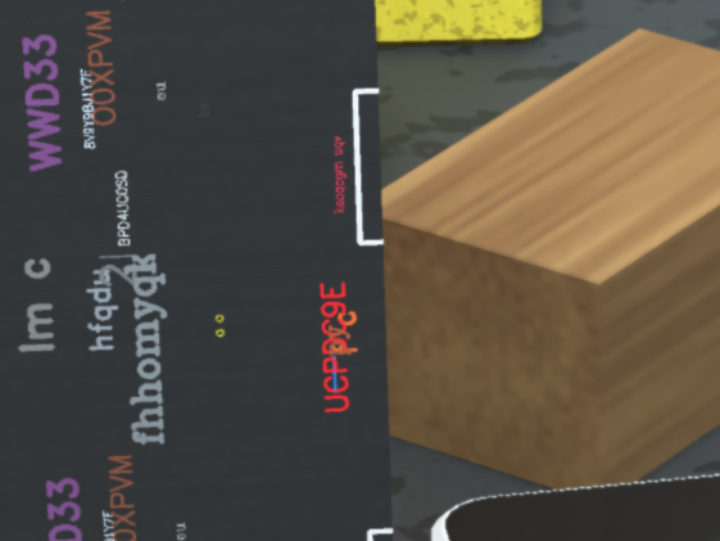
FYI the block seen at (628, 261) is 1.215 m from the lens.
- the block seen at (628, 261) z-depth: 1.215 m
